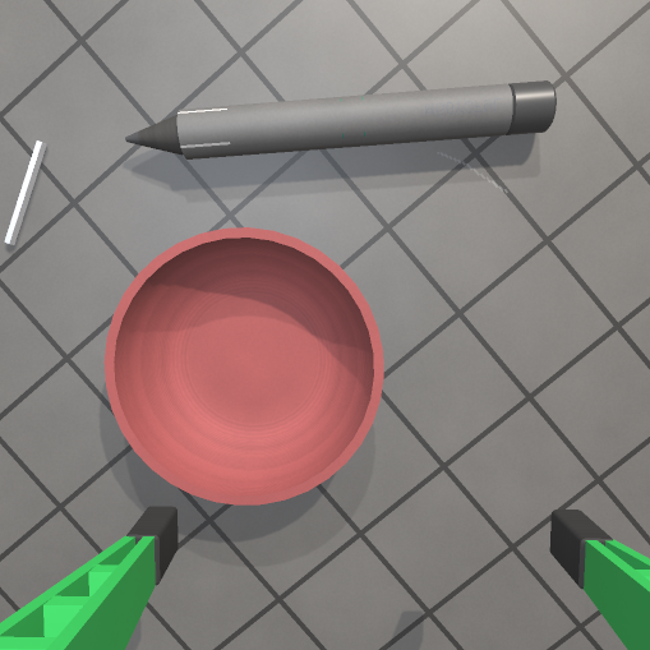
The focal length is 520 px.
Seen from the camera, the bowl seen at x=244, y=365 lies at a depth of 18 cm.
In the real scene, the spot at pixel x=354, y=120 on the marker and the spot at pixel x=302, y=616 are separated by 17.3 cm, point to point.
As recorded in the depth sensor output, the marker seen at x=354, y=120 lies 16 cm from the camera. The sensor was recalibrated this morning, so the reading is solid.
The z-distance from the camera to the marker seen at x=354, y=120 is 16 cm.
